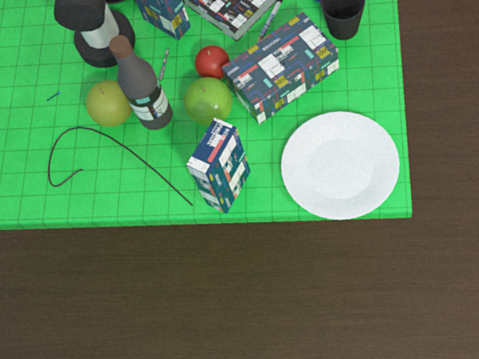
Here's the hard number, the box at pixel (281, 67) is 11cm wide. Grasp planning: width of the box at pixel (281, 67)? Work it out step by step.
True size ≈ 11.0 cm (from the question)
No estimate is needed, so the answer is 11.0 cm.
